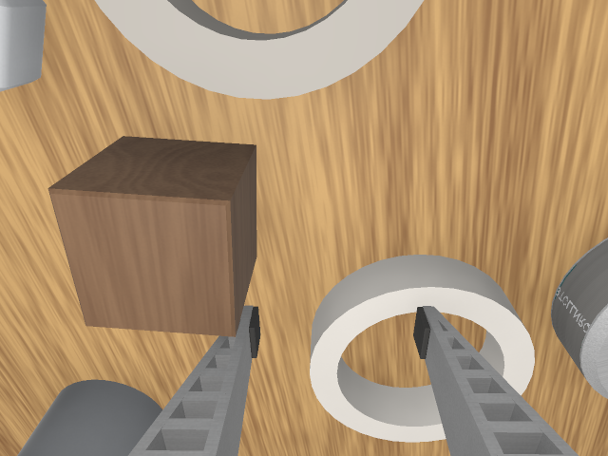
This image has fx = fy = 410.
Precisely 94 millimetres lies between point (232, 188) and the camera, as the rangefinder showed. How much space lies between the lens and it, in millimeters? Using the given value, 94 millimetres.
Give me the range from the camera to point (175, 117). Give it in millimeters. The depth is 119 millimetres.
